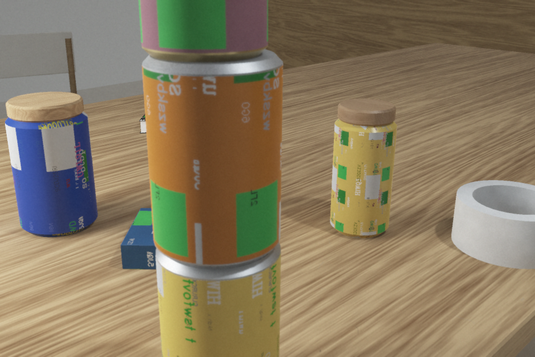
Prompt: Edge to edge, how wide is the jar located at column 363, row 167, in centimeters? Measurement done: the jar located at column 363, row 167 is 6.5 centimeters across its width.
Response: 6.5

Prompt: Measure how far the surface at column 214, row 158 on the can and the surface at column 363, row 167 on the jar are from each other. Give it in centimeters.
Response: 33.5

